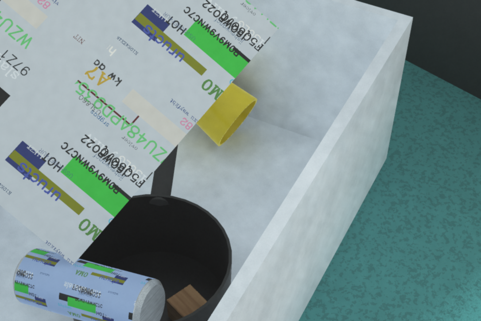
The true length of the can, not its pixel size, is 0.14 m.
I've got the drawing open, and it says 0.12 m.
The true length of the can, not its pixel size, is 0.12 m.
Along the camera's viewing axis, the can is 0.62 m out.
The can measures 0.04 m across.
